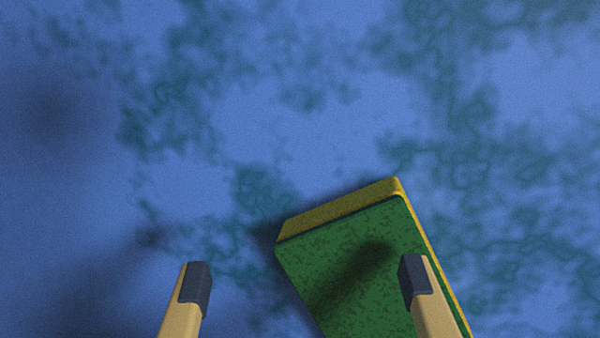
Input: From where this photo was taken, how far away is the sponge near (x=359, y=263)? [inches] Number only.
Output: 6
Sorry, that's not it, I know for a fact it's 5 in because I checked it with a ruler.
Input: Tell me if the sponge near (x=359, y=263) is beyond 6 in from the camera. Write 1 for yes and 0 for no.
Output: 0
